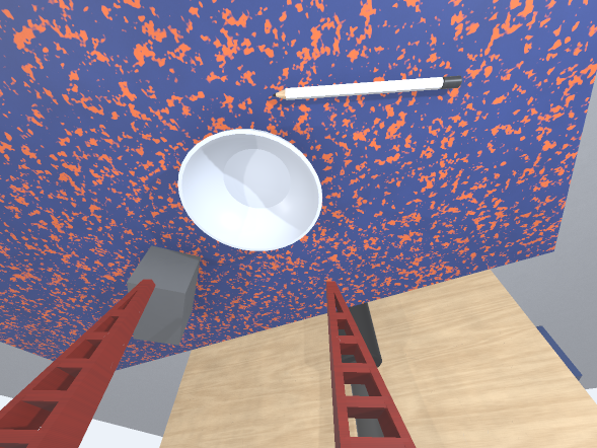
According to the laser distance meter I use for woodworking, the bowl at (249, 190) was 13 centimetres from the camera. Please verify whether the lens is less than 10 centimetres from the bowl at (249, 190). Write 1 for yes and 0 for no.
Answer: 0
